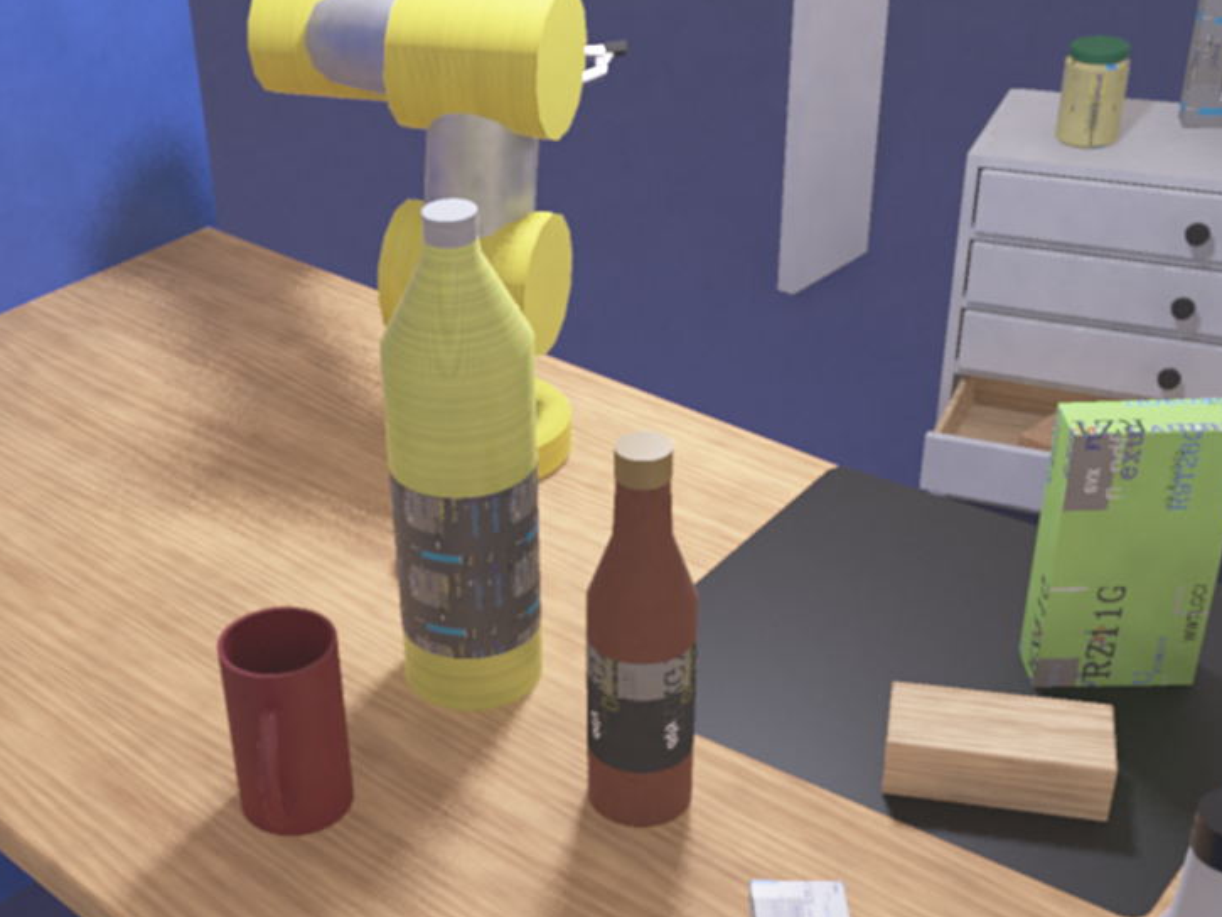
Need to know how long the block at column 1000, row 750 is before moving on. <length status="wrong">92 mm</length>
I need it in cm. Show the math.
Depth ~ 98.8 cm
Edge pixels: (886, 738), (1114, 764)
Size in pixels = sqrt((1114 - 886)**2 + (764 - 738)**2) = 229 px
Focal length ~ 1800 px
Real size = depth * size in pixels / focal length = 98.8 * 229 / 1800 = 12.6 cm
